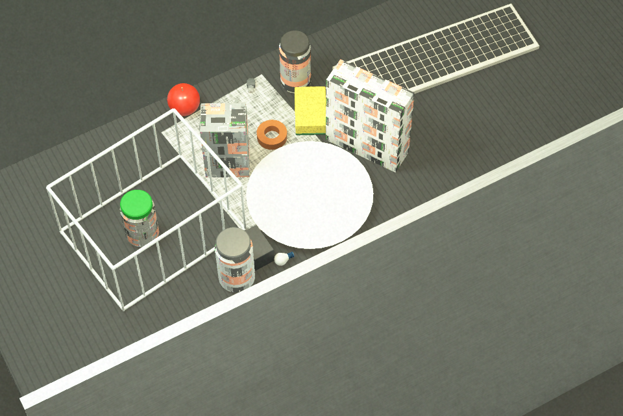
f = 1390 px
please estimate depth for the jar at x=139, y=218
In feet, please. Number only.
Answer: 8.8
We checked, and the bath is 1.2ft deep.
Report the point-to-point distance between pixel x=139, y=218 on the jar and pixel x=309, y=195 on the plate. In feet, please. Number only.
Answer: 1.2
